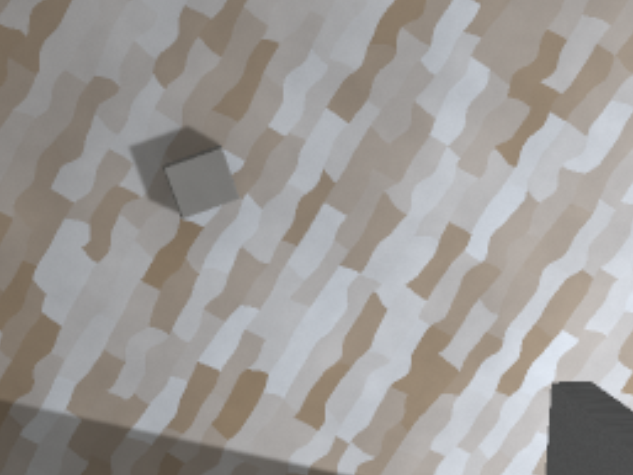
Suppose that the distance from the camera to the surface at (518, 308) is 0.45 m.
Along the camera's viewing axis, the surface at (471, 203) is 0.435 m out.
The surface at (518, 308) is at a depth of 0.45 m.
